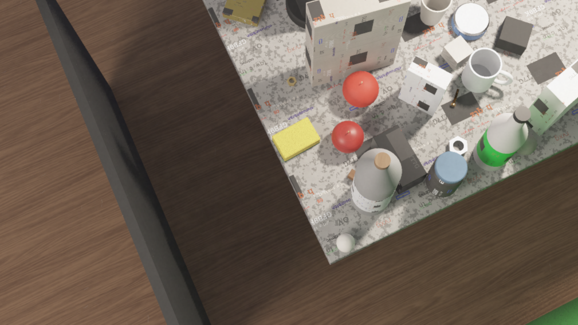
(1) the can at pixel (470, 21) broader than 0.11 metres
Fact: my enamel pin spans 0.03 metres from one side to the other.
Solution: No
